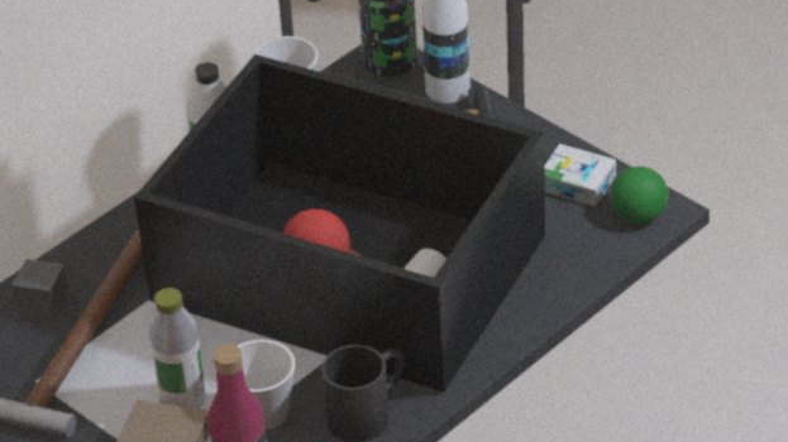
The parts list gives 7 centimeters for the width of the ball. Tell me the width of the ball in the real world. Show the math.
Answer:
Actual size ≈ 7.0 cm (from the question)
There's nothing to calculate: the width is 7.0 cm.
